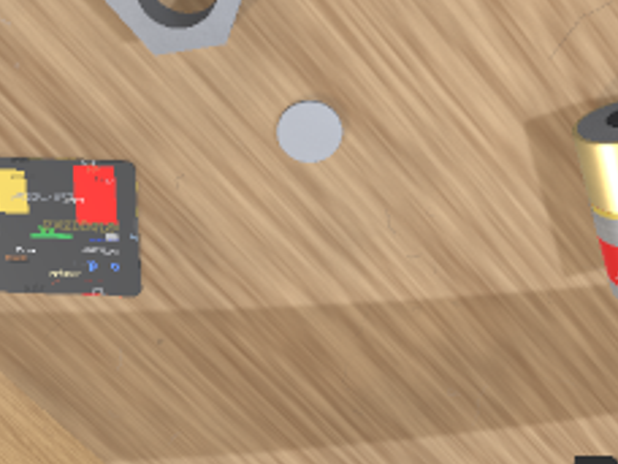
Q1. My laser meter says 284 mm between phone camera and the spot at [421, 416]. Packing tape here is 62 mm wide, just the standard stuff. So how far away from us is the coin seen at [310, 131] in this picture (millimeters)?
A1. 240 mm

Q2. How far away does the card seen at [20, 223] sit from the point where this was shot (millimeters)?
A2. 255 mm

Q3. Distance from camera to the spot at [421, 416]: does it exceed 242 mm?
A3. yep

